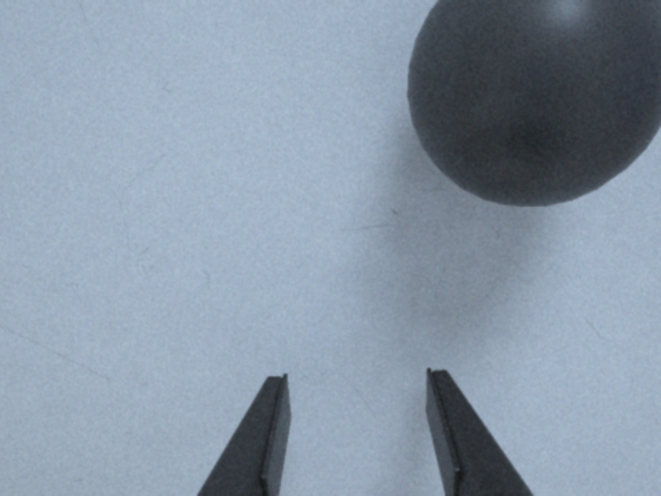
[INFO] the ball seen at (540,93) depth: 6.4 cm
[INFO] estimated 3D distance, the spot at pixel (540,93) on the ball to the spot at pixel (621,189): 6.1 cm
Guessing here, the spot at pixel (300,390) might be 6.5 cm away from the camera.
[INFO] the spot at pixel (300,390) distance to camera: 12.9 cm
